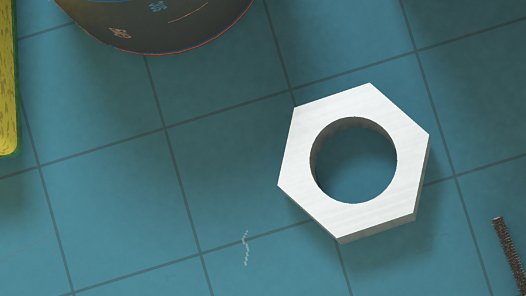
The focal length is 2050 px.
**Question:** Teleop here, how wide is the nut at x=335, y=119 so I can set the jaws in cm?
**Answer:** 4.4 centimetres or so.

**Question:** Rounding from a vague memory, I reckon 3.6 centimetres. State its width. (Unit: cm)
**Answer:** My estimate is 4.4 centimetres.

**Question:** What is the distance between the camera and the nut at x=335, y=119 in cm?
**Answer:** I'd estimate 57.3 centimetres.

